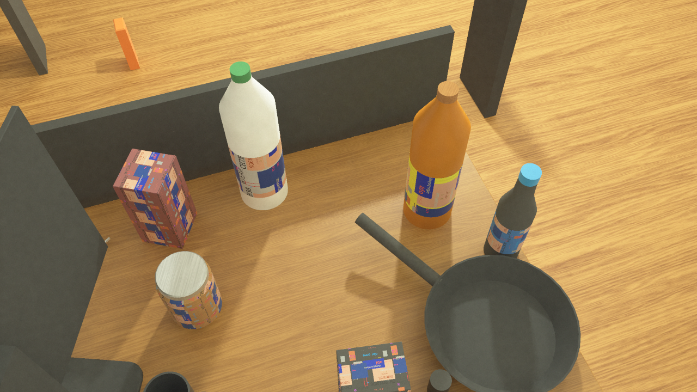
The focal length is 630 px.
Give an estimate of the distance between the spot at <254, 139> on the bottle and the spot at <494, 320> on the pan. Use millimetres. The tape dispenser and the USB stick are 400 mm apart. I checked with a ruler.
484

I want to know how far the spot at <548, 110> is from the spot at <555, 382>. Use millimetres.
1710

